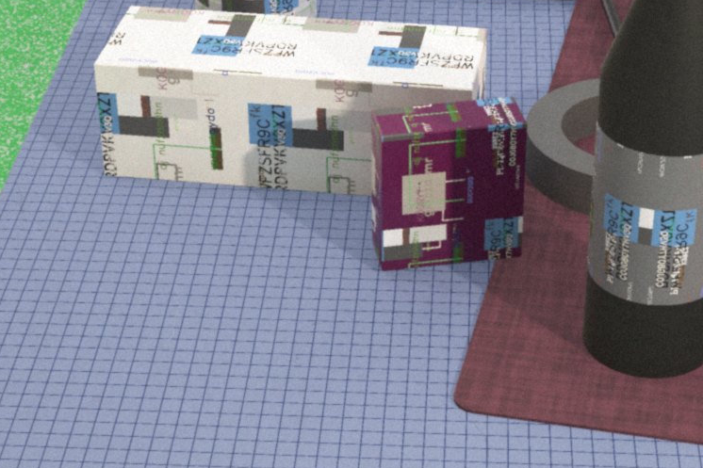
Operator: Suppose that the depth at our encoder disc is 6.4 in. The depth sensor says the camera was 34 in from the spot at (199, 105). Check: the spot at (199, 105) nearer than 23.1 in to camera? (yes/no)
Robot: no
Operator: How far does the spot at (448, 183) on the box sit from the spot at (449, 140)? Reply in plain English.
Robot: The vector from the spot at (448, 183) on the box to the spot at (449, 140) has a length of 0.8 in.
